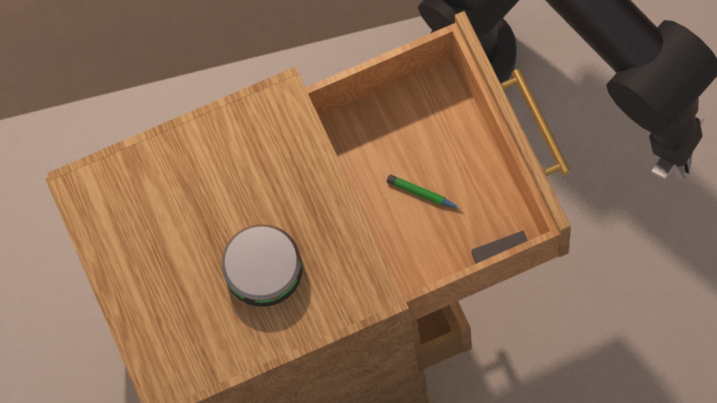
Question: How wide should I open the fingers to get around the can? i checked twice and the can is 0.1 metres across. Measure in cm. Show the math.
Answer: Physical size = 10.0 cm, as given
No estimate is needed, so the answer is 10.0 cm.
